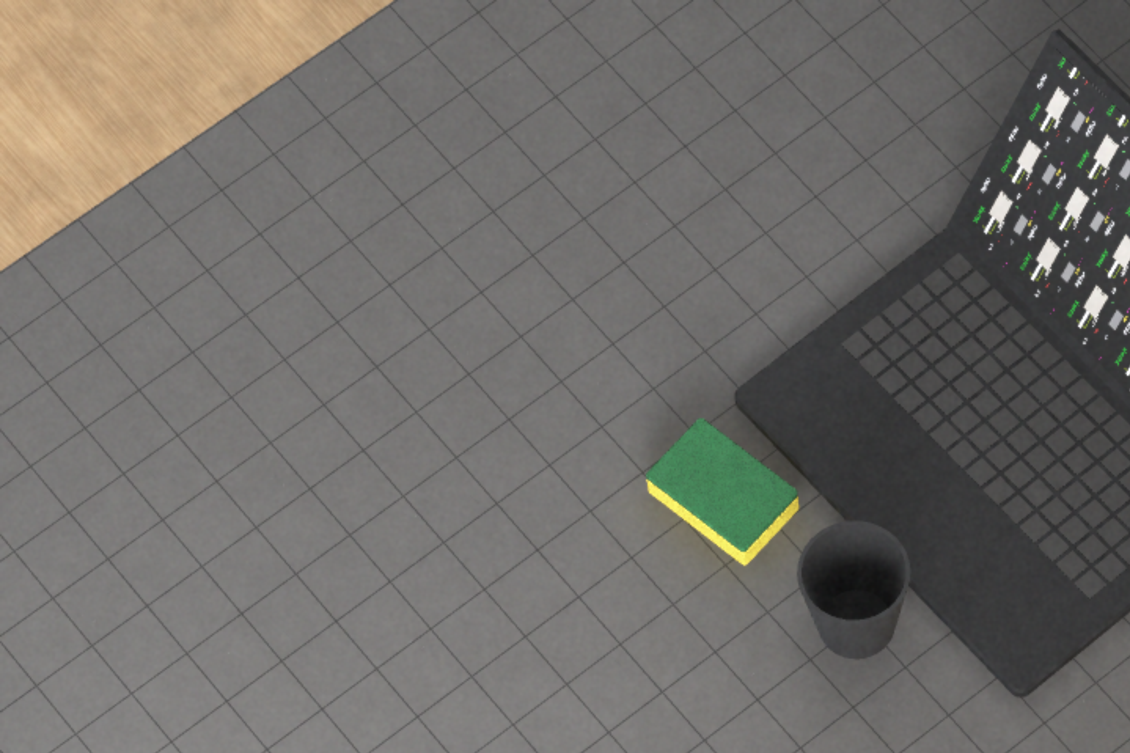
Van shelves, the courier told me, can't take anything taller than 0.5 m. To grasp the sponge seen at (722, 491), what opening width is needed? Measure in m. 0.06 m.
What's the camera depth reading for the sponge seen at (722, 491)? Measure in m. 3.08 m.
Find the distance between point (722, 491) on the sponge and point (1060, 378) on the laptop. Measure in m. 0.25 m.
